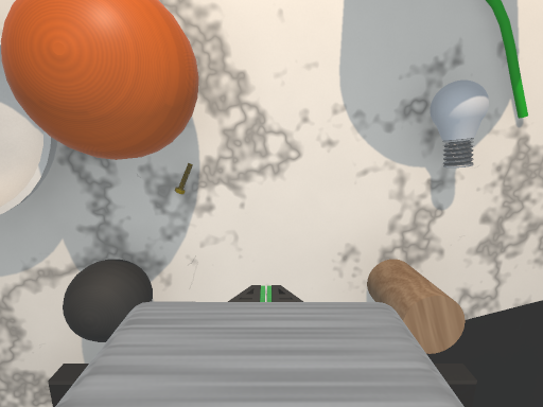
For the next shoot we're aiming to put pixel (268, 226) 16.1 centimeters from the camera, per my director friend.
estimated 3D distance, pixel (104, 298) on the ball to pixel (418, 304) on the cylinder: 14 centimeters
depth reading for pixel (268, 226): 16.9 centimeters
